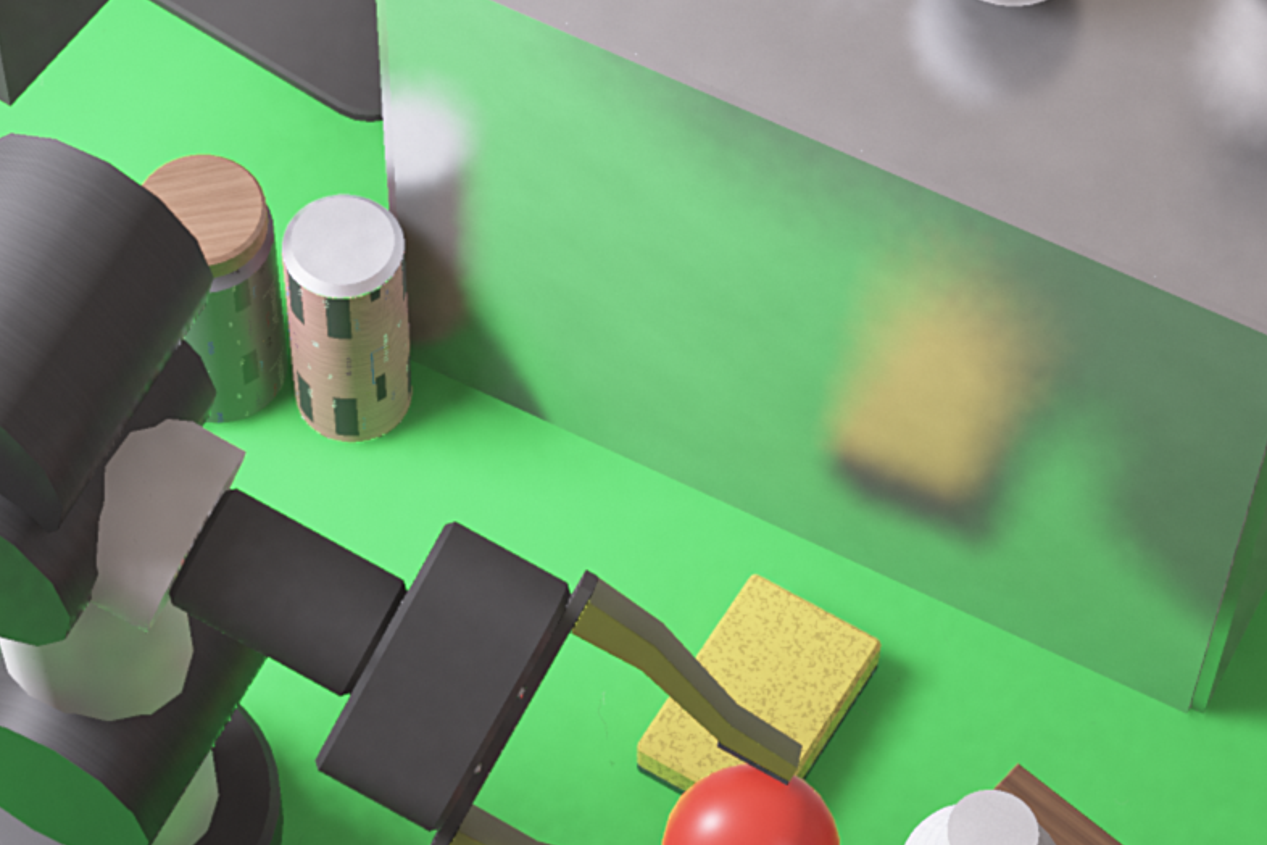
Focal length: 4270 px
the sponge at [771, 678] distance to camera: 1.9 m
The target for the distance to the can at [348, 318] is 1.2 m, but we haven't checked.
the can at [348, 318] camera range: 1.9 m
